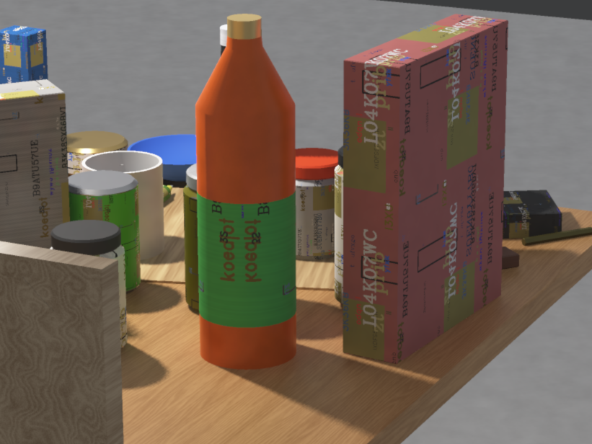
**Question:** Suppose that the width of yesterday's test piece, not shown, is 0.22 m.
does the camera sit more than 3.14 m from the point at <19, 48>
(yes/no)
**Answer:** no

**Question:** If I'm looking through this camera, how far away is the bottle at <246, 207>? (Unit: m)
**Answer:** 1.93

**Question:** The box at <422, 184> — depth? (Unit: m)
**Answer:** 1.98

